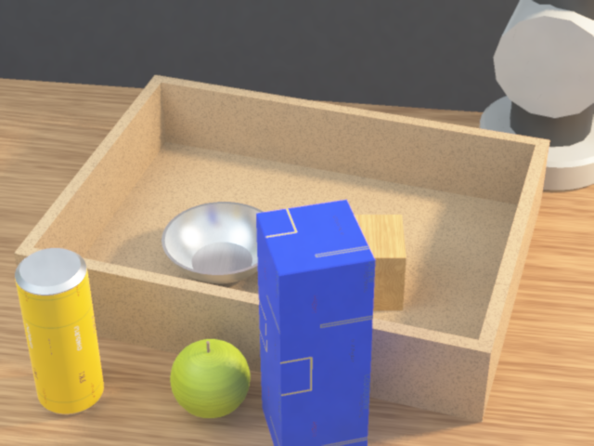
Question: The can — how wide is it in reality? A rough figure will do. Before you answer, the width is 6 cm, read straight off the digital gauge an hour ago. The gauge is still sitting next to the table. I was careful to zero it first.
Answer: 6 cm

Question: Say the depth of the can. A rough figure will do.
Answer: 106 cm

